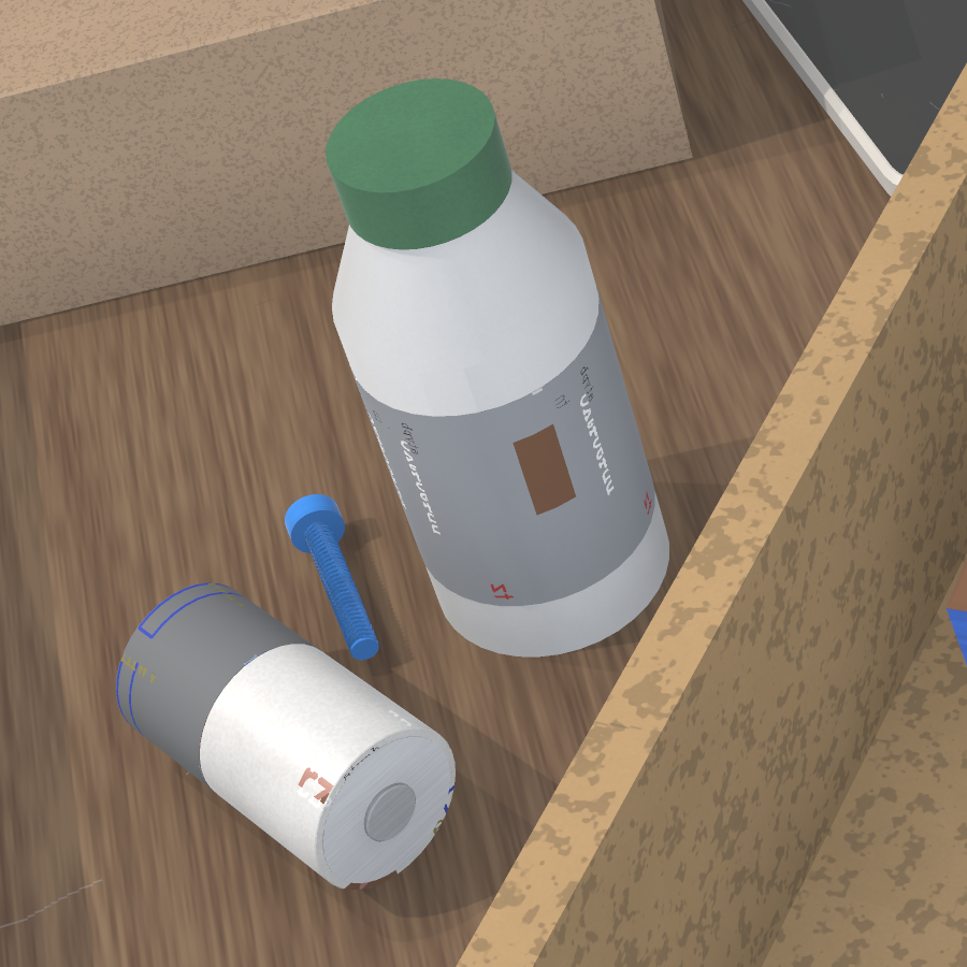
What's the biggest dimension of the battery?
6.8 centimeters
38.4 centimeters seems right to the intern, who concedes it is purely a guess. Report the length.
6.8 centimeters
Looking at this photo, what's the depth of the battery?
51.3 centimeters
